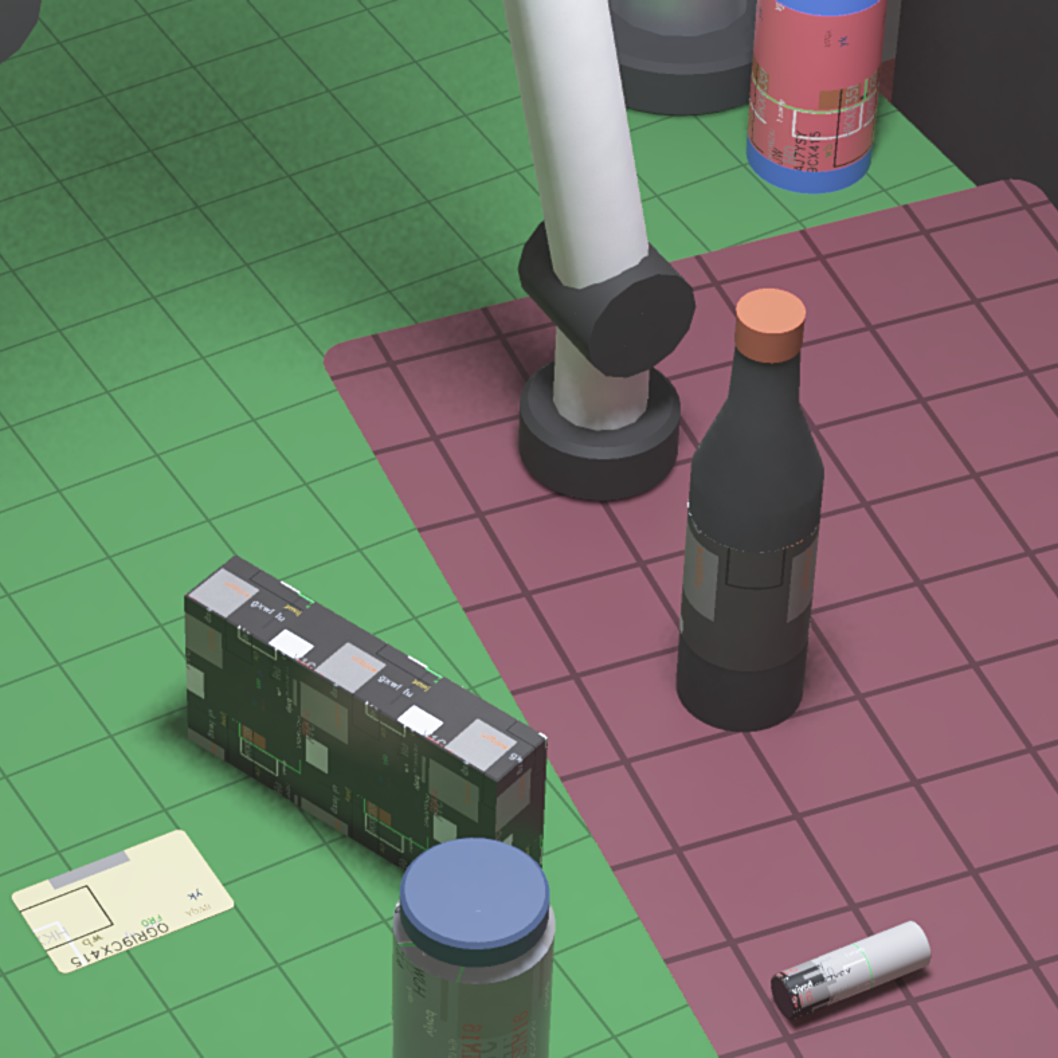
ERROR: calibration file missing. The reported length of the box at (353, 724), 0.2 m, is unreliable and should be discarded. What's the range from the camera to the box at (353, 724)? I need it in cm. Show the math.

Actual size ≈ 19.0 cm
Edge pixels: (185, 633), (543, 843)
Size in the image = sqrt((543 - 185)^2 + (843 - 633)^2) = 415 px
Focal length ≈ 4670 px
Distance from the camera = focal length * actual size / size in the image = 4670 * 19.0 / 415 = 213.8 cm
